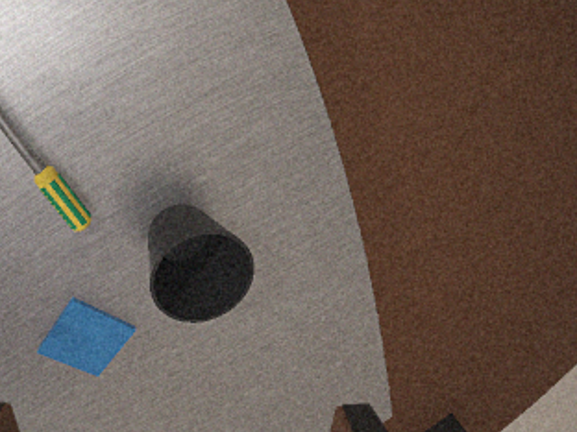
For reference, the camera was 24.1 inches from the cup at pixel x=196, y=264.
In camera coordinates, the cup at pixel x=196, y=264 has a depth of 24.1 inches.
